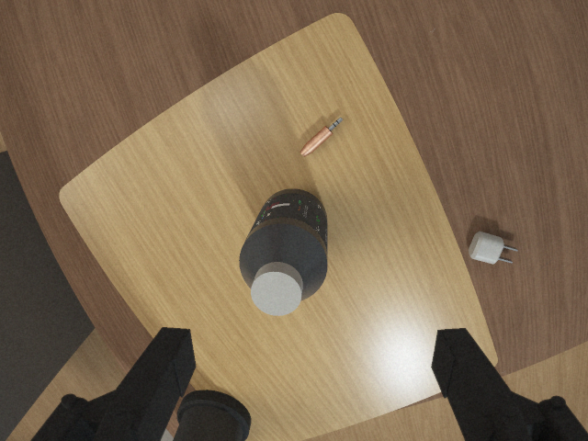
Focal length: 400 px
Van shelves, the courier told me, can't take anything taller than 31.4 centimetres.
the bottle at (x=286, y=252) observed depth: 24.2 centimetres.
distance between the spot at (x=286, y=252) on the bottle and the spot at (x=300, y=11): 19.3 centimetres.
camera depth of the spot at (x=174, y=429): 45.9 centimetres.
